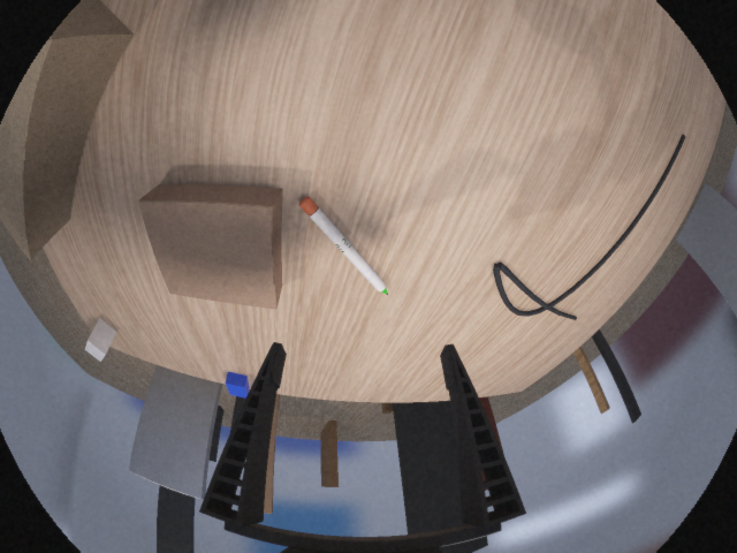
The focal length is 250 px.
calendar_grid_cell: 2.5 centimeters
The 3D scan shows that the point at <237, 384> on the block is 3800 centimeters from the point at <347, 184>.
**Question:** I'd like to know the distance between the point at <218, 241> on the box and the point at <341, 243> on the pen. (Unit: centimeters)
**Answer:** 8.7 centimeters

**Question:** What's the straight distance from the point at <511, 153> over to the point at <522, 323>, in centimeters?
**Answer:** 23.7 centimeters

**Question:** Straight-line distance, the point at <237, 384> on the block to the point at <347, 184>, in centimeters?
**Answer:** That 3800 centimeters doesn't fit this picture. I'd estimate 33.4 centimeters.

